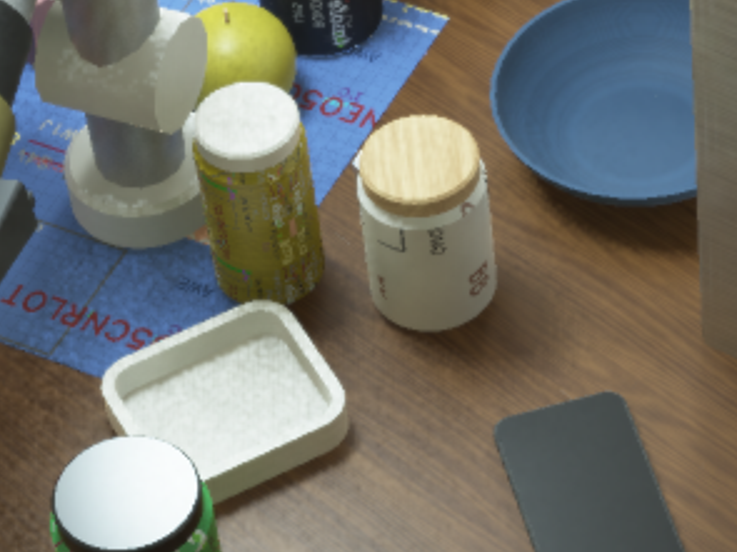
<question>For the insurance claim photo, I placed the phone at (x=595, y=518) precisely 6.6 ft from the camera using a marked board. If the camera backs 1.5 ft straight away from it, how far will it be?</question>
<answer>8.1 ft</answer>
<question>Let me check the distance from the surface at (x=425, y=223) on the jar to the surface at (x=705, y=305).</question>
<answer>0.5 ft</answer>
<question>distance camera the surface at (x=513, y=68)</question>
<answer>7.2 ft</answer>
